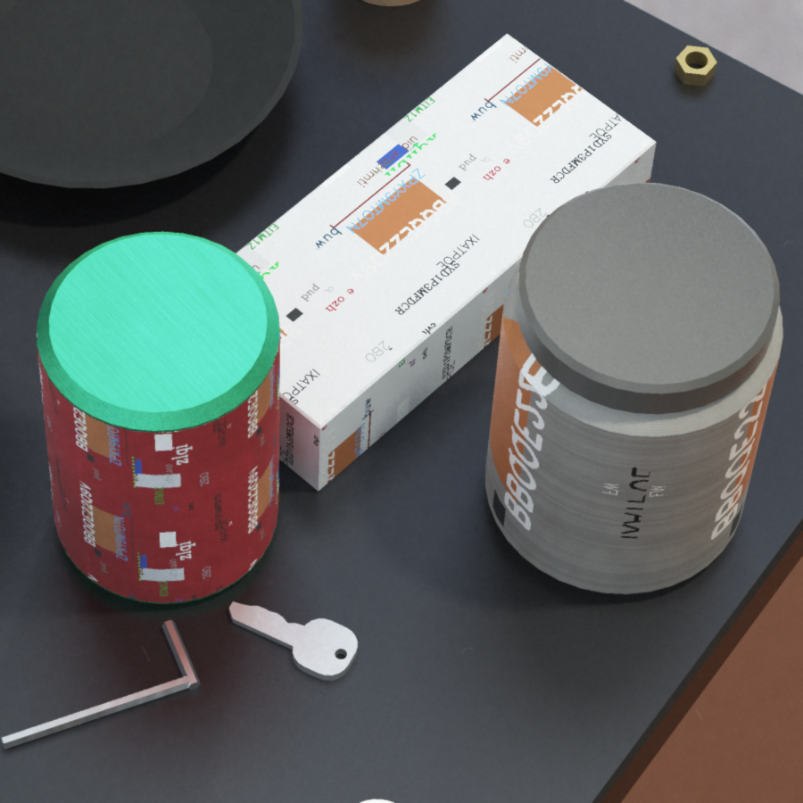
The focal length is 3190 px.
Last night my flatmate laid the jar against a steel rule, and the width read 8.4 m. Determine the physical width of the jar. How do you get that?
8.4 m can't be right, so I'll go by the picture.
Depth ~ 98.3 cm
Opposite edges: (498, 361), (765, 414)
Size in pixels = sqrt((765 - 498)**2 + (414 - 361)**2) = 272 px
Actual size = depth * size in pixels / focal length = 98.3 * 272 / 3190 = 8.4 cm
